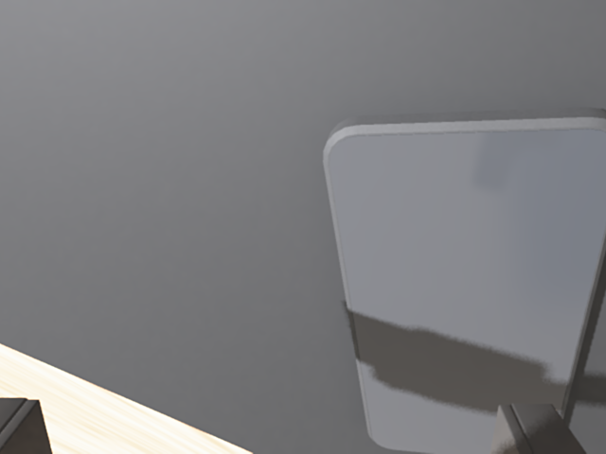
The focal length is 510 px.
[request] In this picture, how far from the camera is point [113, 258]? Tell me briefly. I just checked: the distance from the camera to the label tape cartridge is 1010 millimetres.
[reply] About 180 millimetres.
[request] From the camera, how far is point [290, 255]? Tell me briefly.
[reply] Around 160 millimetres.
